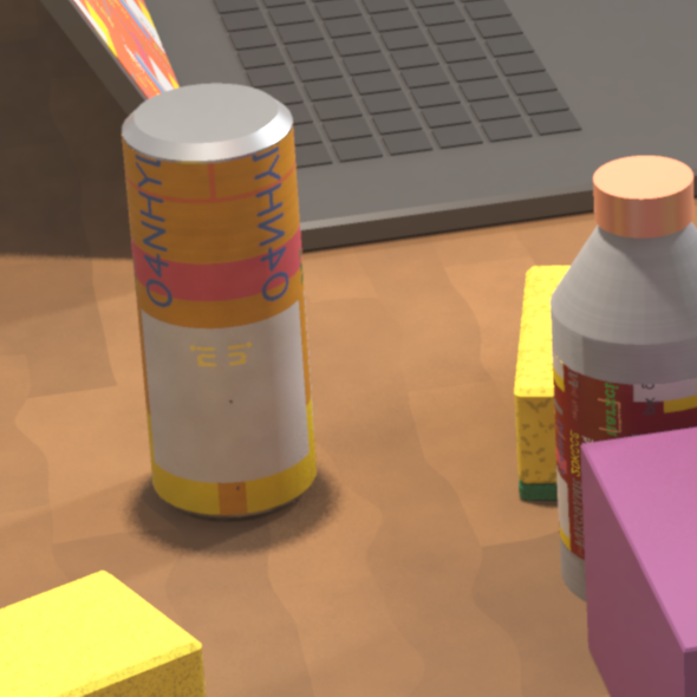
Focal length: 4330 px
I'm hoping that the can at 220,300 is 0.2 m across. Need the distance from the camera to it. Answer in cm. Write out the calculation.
Actual size ~ 5.2 cm
Edges: (137, 309), (303, 295)
Apparent size = sqrt((303 - 137)**2 + (309 - 295)**2) = 167 px
Distance = focal length * actual size / apparent size = 4330 * 5.2 / 167 = 134.8 cm
